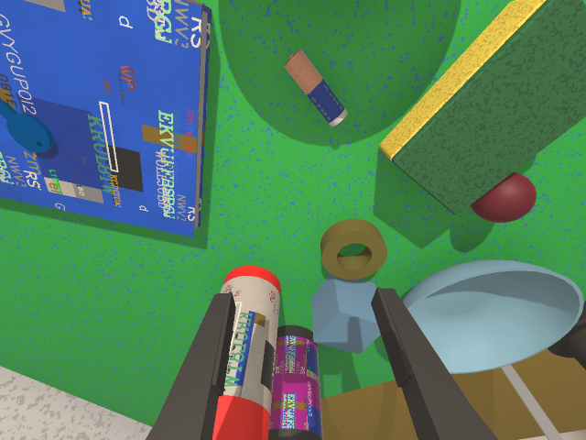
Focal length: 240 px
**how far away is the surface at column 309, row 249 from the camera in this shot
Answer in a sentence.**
It's roughly 0.247 m from the lens.

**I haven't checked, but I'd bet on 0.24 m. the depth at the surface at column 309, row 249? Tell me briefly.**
Depth: 0.247 m.

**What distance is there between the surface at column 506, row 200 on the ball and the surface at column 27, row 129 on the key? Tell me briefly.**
About 0.338 m.

